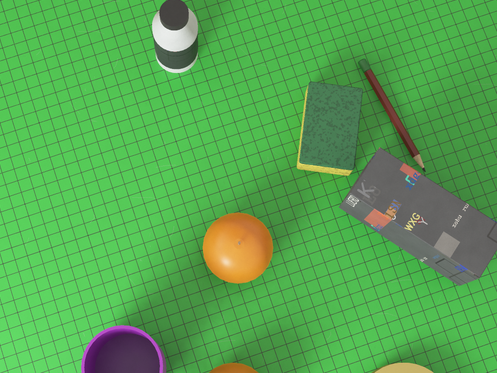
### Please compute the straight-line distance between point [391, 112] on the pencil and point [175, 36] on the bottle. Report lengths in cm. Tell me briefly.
26.5 centimeters

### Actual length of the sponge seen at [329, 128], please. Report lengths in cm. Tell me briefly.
around 9.7 centimeters

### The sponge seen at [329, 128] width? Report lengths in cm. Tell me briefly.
About 6.2 centimeters across.

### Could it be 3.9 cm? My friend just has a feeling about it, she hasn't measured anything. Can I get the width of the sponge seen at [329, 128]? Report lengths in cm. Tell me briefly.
Somewhere near 6.2 centimeters.

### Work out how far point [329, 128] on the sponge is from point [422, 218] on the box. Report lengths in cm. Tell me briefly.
roughly 14.7 centimeters

